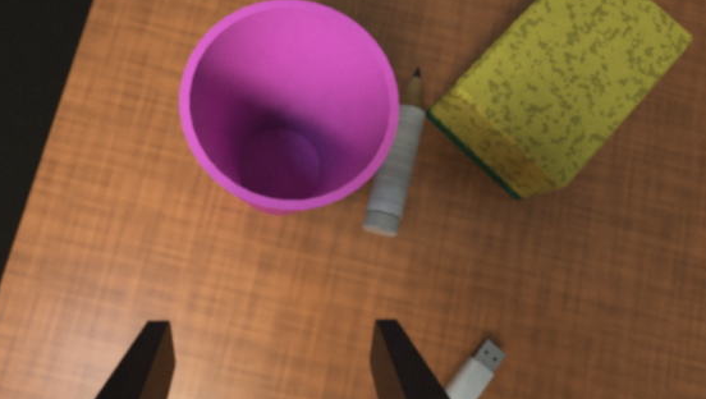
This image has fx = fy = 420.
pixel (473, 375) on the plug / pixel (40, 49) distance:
678 millimetres
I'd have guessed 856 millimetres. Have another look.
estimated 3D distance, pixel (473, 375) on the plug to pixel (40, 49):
678 millimetres
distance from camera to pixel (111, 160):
203 millimetres
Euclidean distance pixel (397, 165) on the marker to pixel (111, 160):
148 millimetres
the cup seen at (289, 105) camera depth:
198 millimetres
